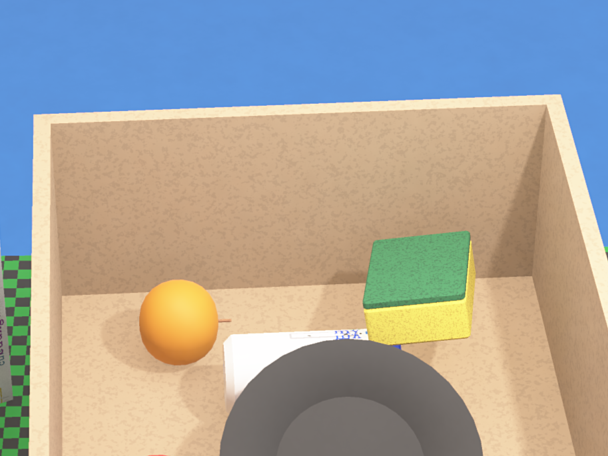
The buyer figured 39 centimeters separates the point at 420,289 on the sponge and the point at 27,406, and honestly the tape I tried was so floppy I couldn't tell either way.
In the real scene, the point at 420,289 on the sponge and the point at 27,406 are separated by 31 centimeters, point to point.
